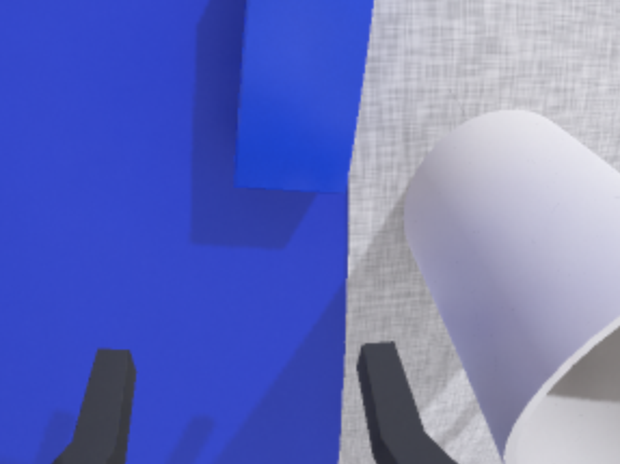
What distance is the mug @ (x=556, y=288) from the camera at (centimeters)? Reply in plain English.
Seen from the camera, the mug @ (x=556, y=288) lies at a depth of 11.2 cm.

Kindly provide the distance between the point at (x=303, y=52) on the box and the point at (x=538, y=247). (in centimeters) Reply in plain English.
The point at (x=303, y=52) on the box and the point at (x=538, y=247) are 8 cm apart.

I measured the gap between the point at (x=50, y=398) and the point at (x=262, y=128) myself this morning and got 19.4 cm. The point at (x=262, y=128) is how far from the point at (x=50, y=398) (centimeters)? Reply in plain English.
The straight-line distance between the point at (x=50, y=398) and the point at (x=262, y=128) is 19.4 cm.

